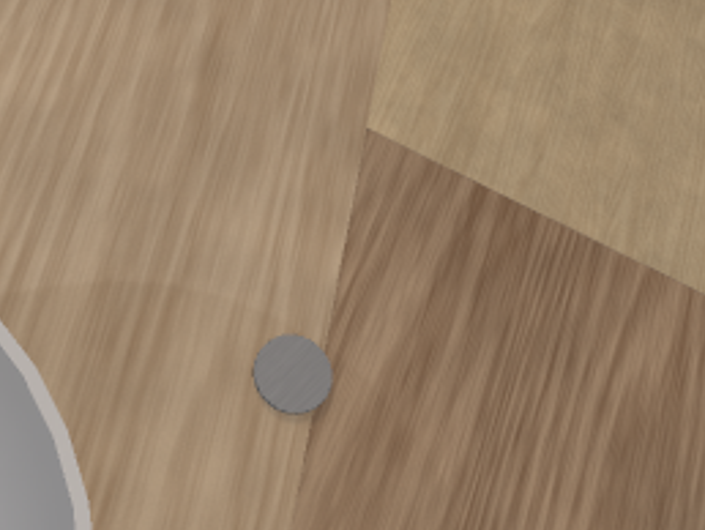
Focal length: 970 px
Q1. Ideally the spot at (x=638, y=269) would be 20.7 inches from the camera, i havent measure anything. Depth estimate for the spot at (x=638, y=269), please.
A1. 13.5 inches.

